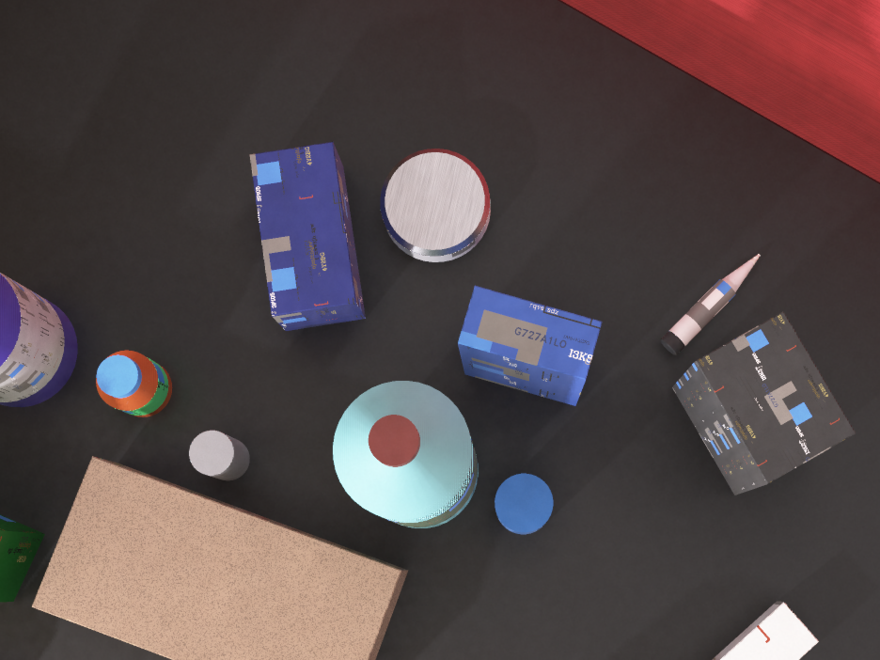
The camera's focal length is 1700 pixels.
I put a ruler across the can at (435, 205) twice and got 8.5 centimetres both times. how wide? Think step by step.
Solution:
Actual size ≈ 8.5 cm (your figure)
So the width is 8.5 cm.
